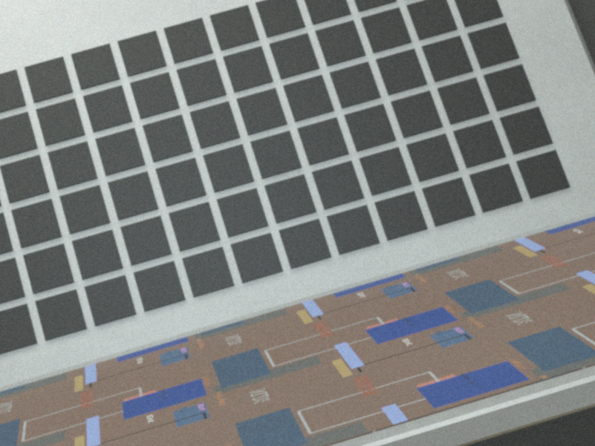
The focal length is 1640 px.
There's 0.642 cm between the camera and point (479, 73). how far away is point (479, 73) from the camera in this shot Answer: Roughly 0.642 meters. The 0.642 cm figure must have the wrong number or unit.
